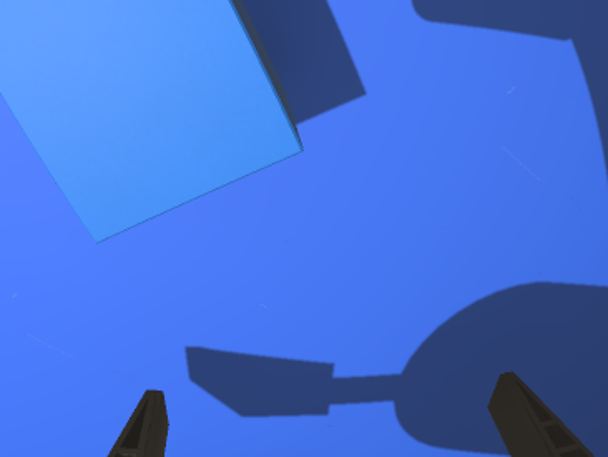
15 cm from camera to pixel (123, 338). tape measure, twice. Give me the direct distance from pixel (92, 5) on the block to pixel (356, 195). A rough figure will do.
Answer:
9 cm
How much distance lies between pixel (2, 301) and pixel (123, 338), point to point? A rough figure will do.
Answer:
4 cm
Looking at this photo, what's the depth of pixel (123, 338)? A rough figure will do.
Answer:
15 cm
